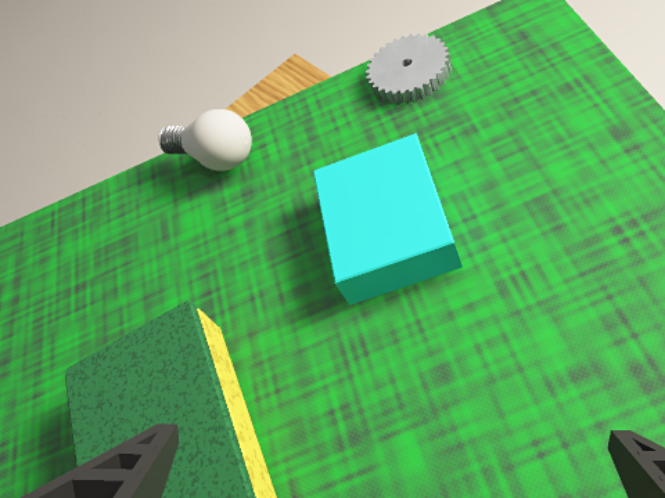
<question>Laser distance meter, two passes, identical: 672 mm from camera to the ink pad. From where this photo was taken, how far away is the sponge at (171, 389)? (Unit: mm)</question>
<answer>Approximately 270 mm.</answer>
